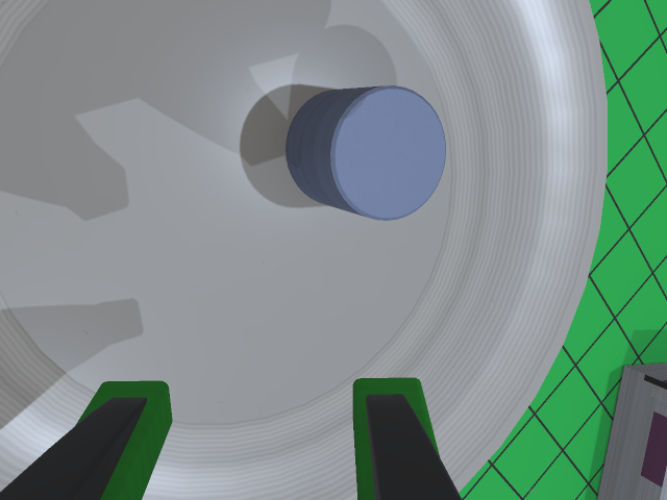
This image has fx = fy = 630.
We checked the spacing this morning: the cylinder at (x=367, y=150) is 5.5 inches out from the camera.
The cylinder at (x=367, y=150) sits 5.5 inches from the camera.
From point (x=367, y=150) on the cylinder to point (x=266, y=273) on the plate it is 1.8 inches.
